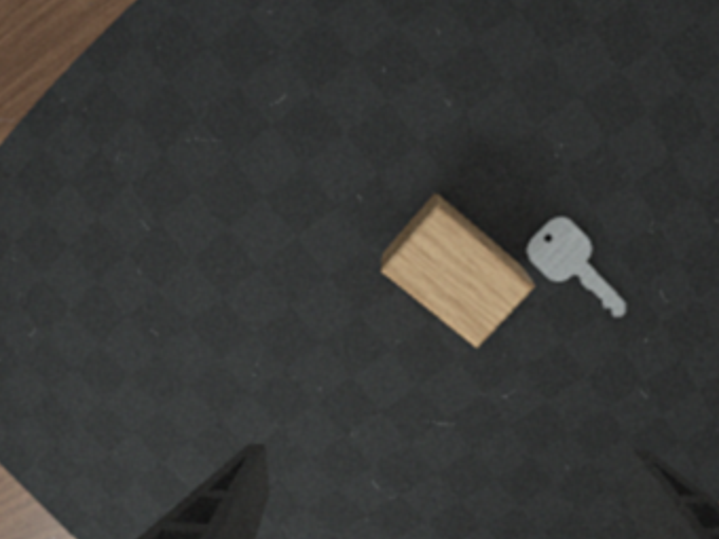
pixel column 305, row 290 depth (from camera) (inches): 11
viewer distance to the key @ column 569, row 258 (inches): 11
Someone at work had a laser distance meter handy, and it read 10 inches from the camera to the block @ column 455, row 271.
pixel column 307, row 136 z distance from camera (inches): 11
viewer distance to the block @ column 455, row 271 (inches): 10
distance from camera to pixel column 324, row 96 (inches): 11
